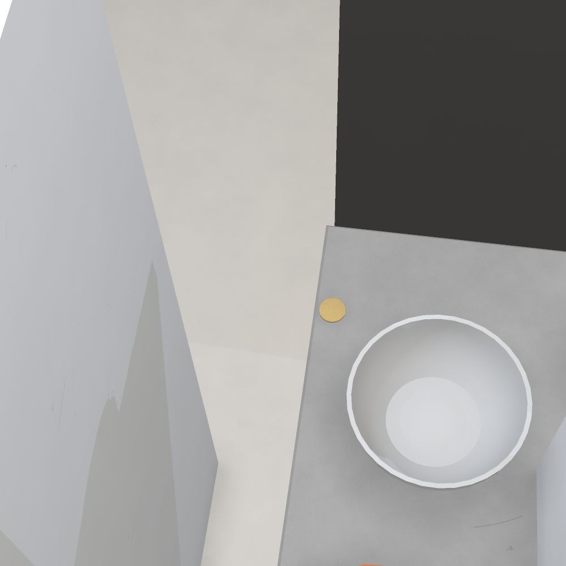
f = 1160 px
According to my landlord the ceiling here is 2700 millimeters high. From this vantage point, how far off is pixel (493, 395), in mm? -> 770 millimeters
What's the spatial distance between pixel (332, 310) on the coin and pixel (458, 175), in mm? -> 299 millimeters
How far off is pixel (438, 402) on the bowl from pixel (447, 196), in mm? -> 356 millimeters
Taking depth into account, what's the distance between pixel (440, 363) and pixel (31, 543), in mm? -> 295 millimeters
